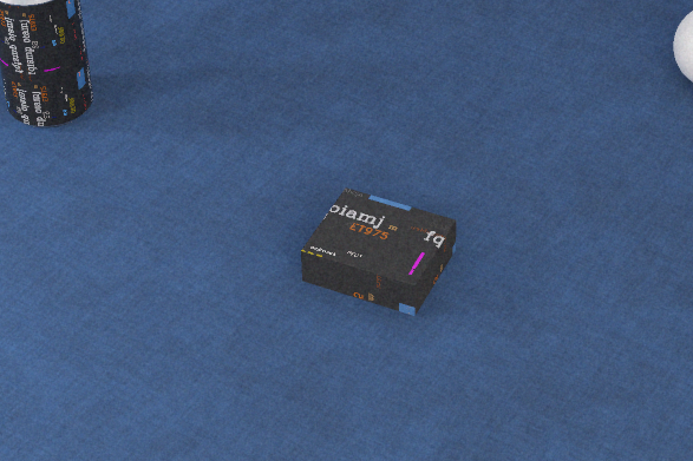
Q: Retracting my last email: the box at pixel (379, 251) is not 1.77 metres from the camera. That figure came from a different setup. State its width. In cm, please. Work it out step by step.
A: Distance from the camera ≈ 128.8 cm
Opposite edges: (315, 230), (442, 270)
Span in pixels = sqrt((442 - 315)^2 + (270 - 230)^2) = 133 px
Focal length ≈ 1860 px
Actual span = distance from the camera * span in pixels / focal length = 128.8 * 133 / 1860 = 9.2 cm
